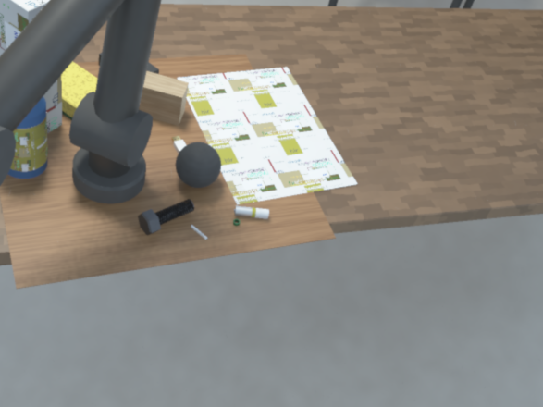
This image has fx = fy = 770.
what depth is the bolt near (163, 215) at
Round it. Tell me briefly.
Roughly 109 cm from the viewpoint.
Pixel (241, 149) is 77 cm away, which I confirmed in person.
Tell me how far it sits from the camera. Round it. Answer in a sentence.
You said it's 77 cm.
